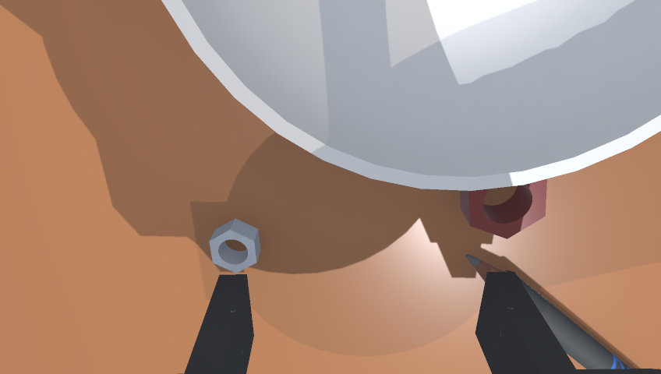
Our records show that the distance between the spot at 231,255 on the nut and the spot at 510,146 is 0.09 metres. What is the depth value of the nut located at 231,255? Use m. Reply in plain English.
0.138 metres.
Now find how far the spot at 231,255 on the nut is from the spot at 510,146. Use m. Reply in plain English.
It comes to 0.09 metres.
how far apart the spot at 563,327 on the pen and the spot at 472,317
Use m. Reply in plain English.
I get 0.028 metres.
